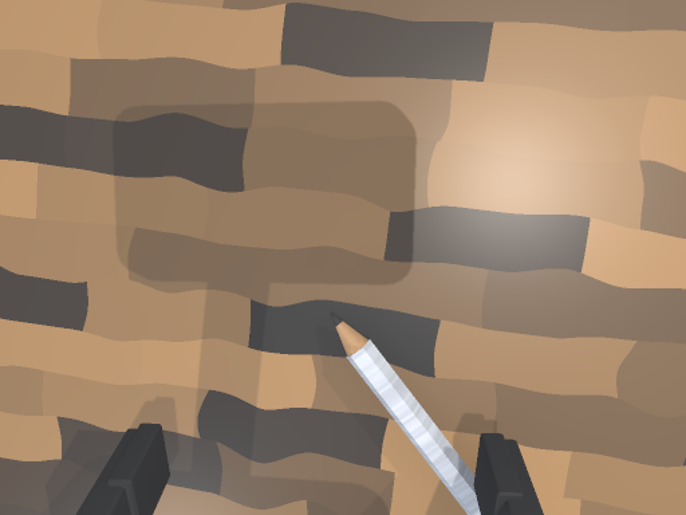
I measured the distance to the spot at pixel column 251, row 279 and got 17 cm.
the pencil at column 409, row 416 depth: 16 cm
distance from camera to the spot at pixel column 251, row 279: 17 cm
